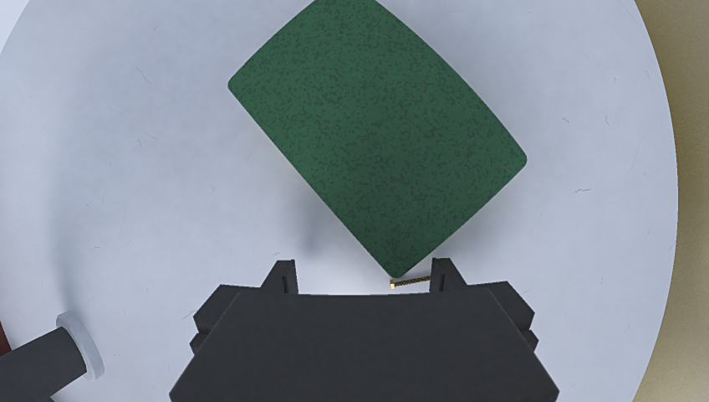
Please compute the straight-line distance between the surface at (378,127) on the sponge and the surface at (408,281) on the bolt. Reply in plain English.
7.3 cm

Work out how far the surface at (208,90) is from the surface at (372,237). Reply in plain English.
Roughly 12.3 cm.

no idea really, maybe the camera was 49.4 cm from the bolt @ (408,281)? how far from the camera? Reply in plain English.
12.7 cm, roughly.

